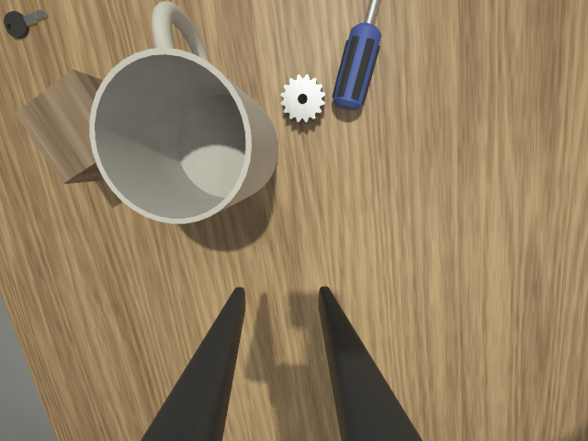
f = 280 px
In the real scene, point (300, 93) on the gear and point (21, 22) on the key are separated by 239 mm, point to point.
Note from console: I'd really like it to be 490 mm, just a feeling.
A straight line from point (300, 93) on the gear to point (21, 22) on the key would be 239 mm long.
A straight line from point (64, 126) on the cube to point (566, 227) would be 382 mm long.
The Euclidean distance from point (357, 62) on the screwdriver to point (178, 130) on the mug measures 150 mm.
